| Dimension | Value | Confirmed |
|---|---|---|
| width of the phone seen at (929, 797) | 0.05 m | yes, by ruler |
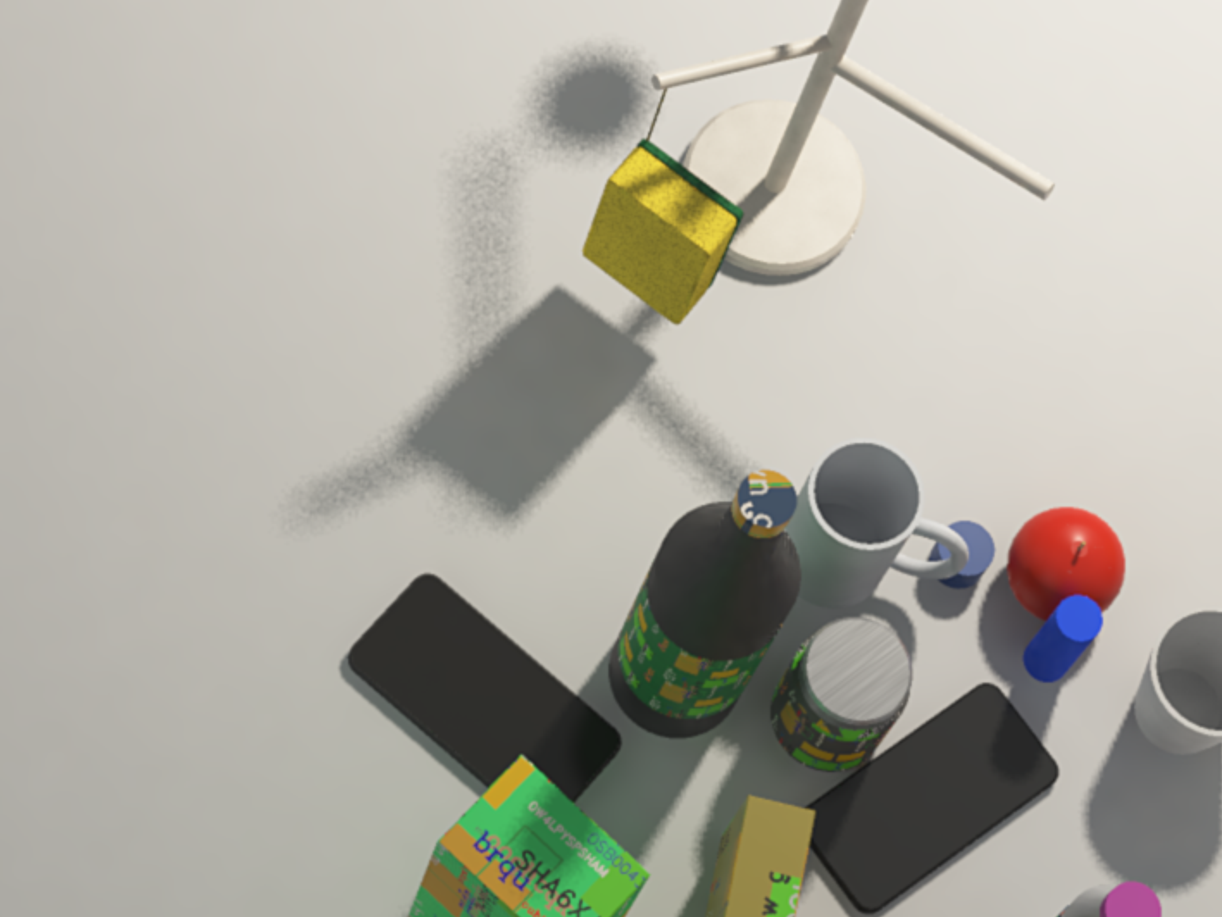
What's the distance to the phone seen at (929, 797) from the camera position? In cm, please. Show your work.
True size = 5.0 cm (as stated)
Endpoints: (891, 747), (965, 849)
Size in the image = √((965 - 891)² + (849 - 747)²) = 126 px
Focal length ≈ 4050 px
Depth = focal length · true size / size in the image = 4050 · 5.0 / 126 = 160.7 cm
